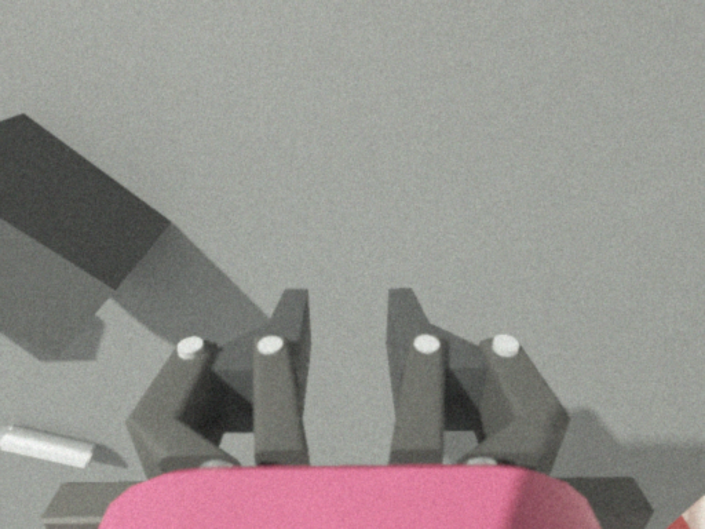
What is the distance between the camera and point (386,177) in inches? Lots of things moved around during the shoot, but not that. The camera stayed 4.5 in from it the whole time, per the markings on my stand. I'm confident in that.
It's 4.5 in away.
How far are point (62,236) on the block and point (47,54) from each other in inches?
Straight line: 1.7 in.
